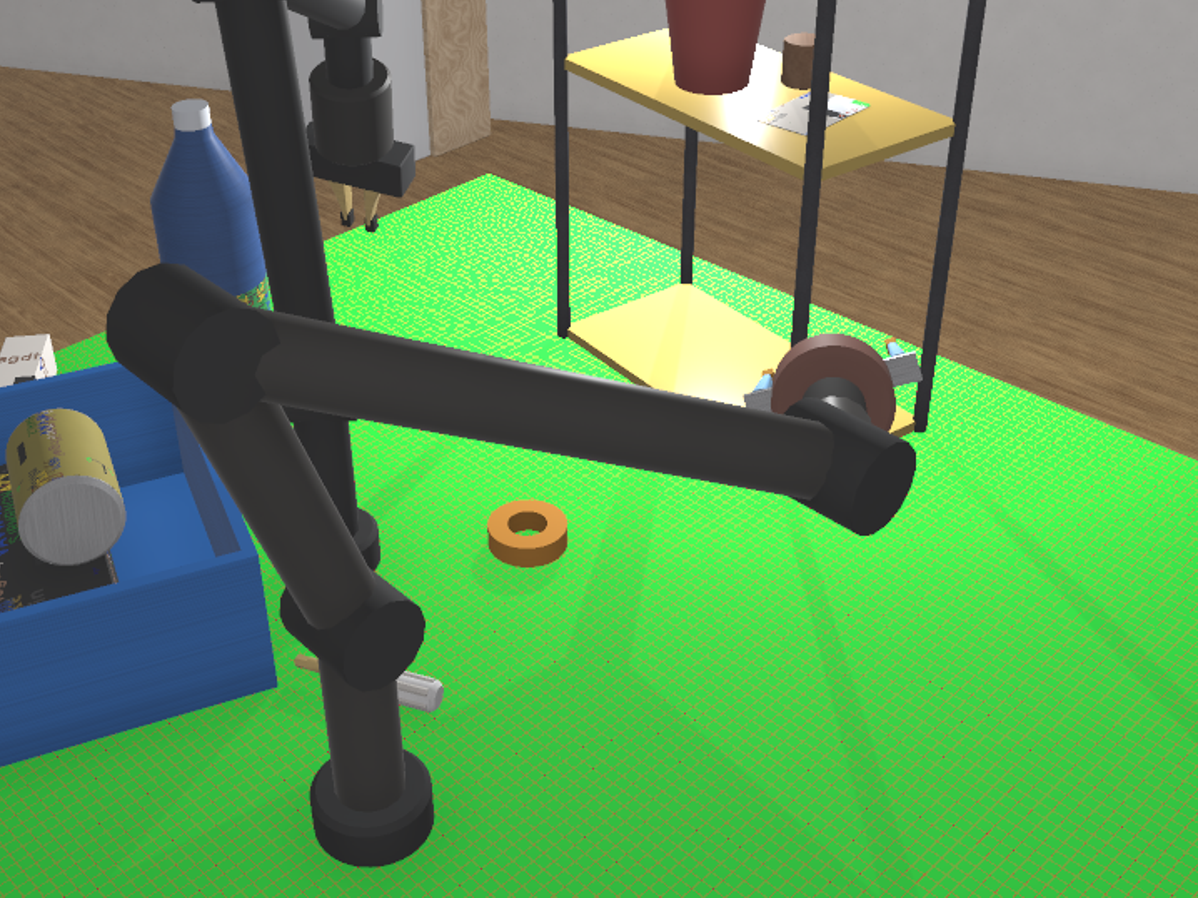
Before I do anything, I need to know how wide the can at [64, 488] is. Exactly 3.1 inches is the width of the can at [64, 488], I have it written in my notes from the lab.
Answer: 3.1 inches
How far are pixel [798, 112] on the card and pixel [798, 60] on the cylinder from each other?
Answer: around 2.5 inches
